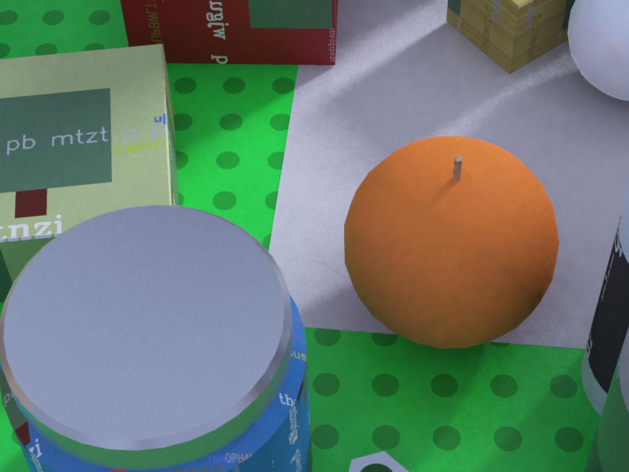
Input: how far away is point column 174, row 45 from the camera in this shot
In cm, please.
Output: 54.3 centimeters
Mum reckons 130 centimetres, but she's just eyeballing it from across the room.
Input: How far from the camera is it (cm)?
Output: 54.3 centimeters
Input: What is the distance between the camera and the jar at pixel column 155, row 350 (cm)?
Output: 35.2 centimeters
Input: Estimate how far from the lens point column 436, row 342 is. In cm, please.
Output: 43.6 centimeters
